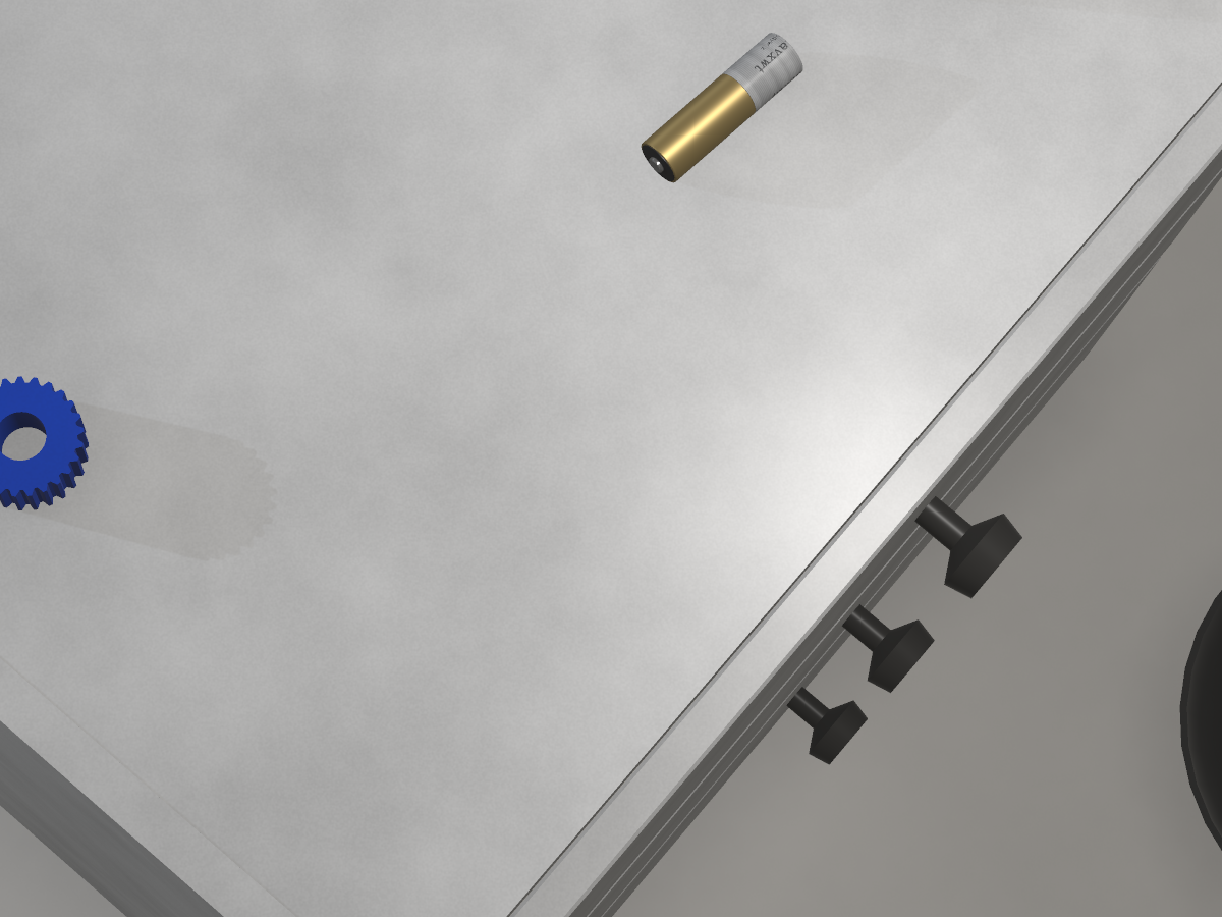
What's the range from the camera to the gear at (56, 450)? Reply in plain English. It's 0.829 m away.
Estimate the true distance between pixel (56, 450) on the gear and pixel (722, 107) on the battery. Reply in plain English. They're about 0.206 m apart.
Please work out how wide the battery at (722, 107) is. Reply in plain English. About 0.014 m.
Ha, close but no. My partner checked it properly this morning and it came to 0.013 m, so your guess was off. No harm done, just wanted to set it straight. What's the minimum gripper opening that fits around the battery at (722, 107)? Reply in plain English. According to the information above, 0.013 m.
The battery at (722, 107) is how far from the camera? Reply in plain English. That's 0.799 m.
